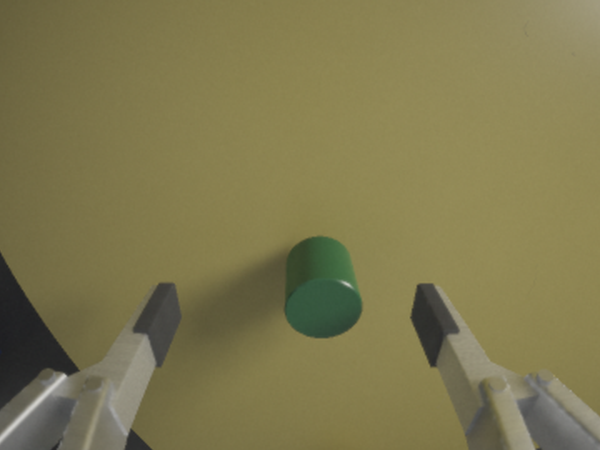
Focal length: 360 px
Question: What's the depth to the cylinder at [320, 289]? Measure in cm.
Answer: 11.2 cm

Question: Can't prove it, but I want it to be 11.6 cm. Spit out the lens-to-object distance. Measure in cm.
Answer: 11.2 cm

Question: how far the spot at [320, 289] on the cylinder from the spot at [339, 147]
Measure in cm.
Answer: 4.9 cm

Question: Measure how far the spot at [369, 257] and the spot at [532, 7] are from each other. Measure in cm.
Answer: 12 cm

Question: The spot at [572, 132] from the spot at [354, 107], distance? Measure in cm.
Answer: 9.6 cm

